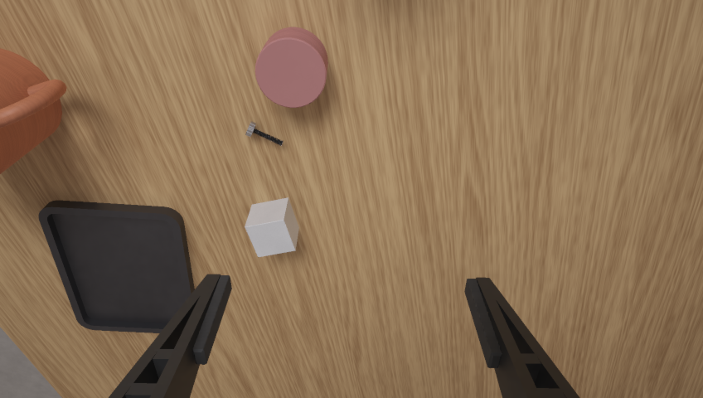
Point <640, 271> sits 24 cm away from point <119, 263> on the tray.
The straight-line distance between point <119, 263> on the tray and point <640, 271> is 24 cm.
